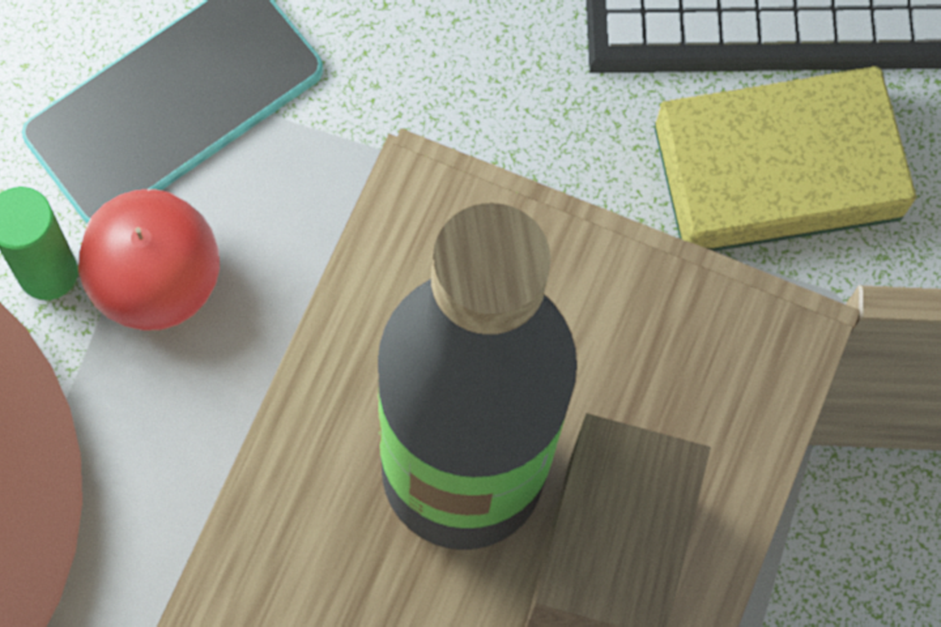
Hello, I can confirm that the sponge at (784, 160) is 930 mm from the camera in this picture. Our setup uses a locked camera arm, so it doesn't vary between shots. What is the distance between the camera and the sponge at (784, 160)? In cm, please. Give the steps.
Distance ≈ 93.0 cm (from the question)
Answer: 93.0 cm
